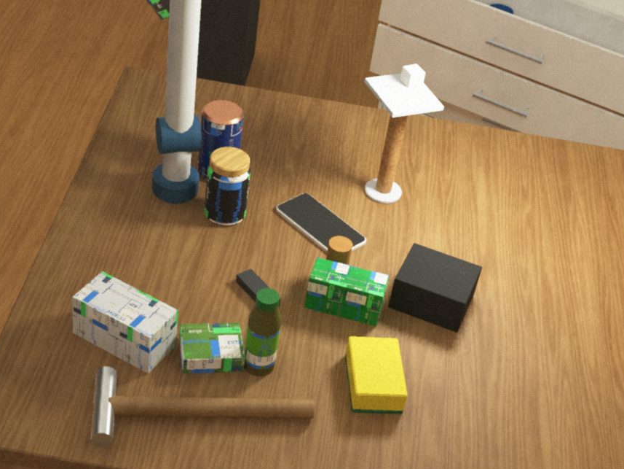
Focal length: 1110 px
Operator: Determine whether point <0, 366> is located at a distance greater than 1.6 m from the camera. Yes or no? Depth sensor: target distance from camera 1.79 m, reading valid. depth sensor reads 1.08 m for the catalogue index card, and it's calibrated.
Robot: Yes
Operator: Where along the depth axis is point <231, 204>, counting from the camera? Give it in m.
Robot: 2.09
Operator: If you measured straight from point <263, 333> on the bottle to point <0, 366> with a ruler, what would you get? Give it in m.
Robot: 0.43
